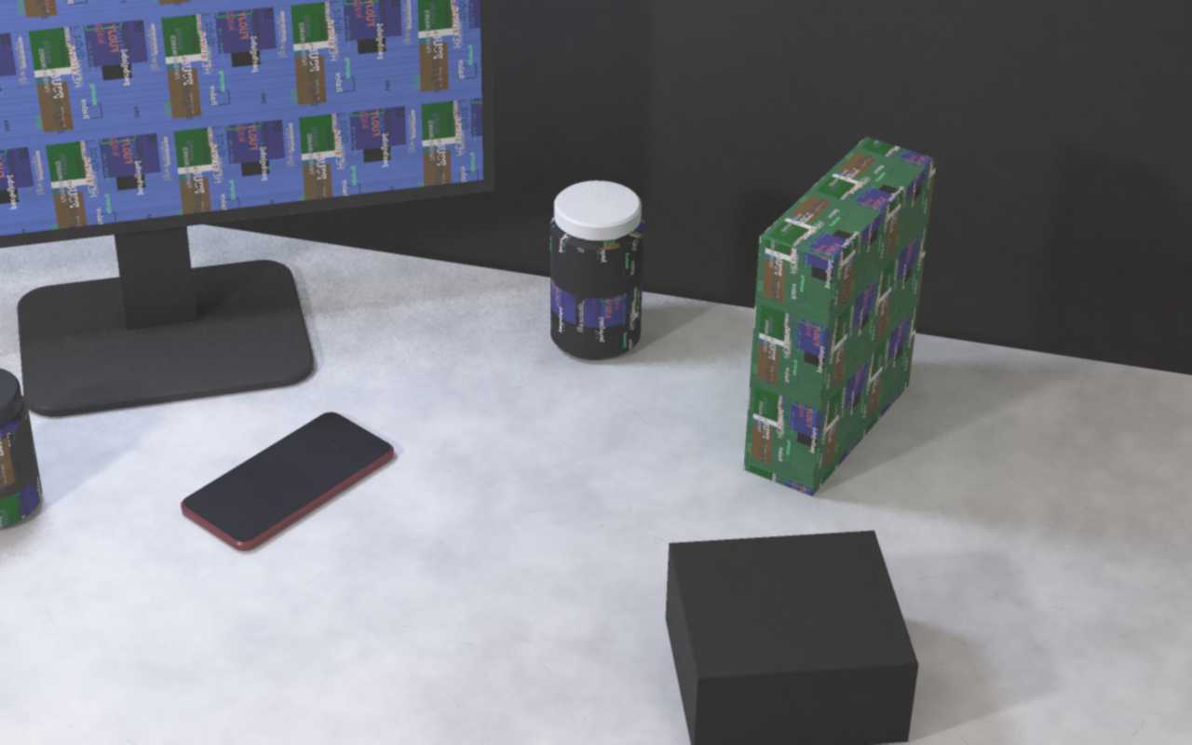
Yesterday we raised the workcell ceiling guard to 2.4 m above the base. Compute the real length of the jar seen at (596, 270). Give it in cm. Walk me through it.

Depth: about 171.2 cm
Edges: (597, 181), (597, 359)
Size in the image = 359 - 181 = 178 px
Focal length: about 2220 px
Physical size = depth * size in the image / focal length = 171.2 * 178 / 2220 = 13.7 cm
